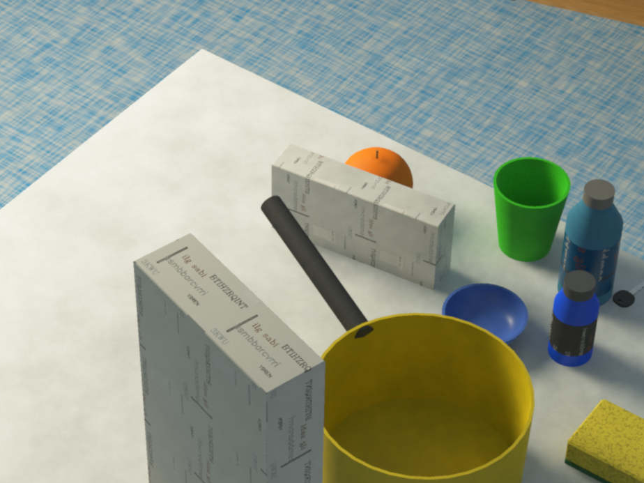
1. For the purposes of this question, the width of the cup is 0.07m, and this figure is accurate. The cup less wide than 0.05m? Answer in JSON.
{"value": false}
